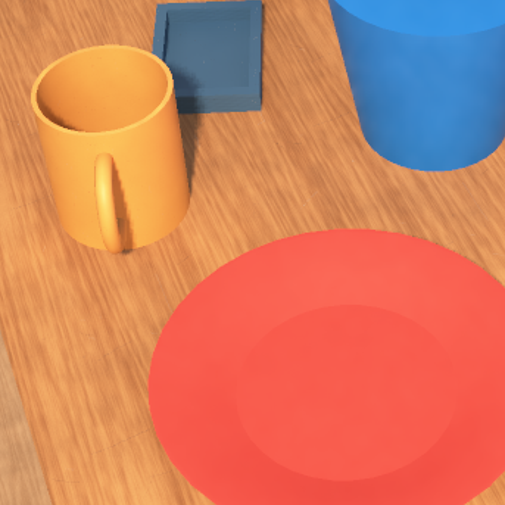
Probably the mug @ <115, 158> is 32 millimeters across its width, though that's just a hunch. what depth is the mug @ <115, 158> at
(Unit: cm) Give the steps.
Physical size ≈ 8.0 cm
Edge pixels: (45, 164), (180, 132)
Size in the image = √((180 − 45)² + (164 − 132)²) = 139 px
Focal length ≈ 1460 px
Distance from the camera = focal length × physical size ÷ size in the image = 1460 × 8.0 ÷ 139 = 84.0 cm
